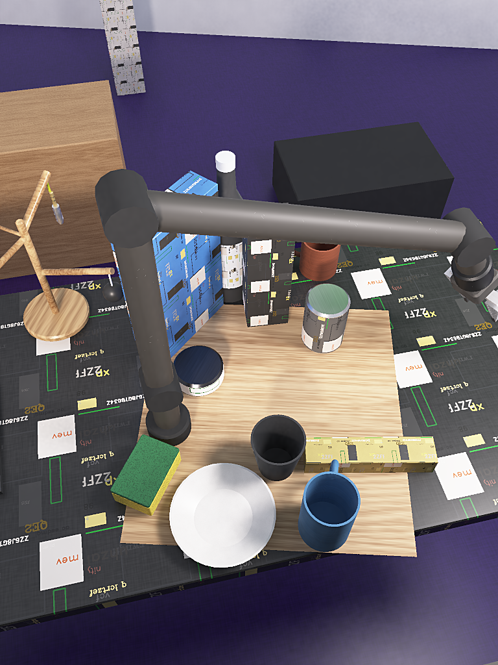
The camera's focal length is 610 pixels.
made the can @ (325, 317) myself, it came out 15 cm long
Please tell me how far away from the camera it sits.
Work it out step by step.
Physical size: about 15.0 cm (as stated)
Edges: (320, 352), (330, 283)
Apparent size = sqrt((330 - 320)^2 + (352 - 283)^2) = 70 px
Distance from the camera = focal length * physical size / apparent size = 610 * 15.0 / 70 = 130.7 cm
